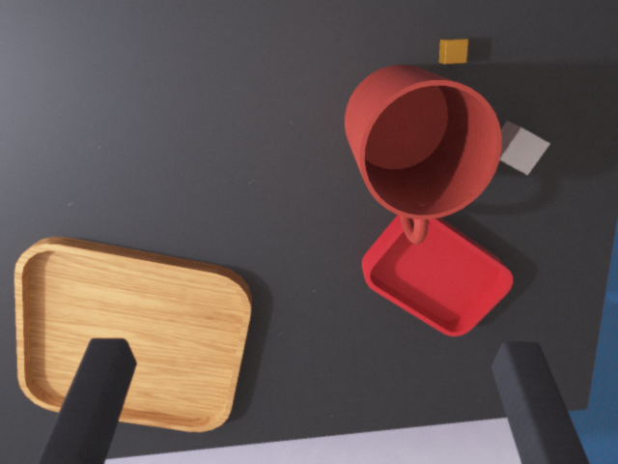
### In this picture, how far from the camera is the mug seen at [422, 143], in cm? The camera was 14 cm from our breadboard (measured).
39.8

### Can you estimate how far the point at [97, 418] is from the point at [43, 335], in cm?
44.4

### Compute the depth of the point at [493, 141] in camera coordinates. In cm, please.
29.5

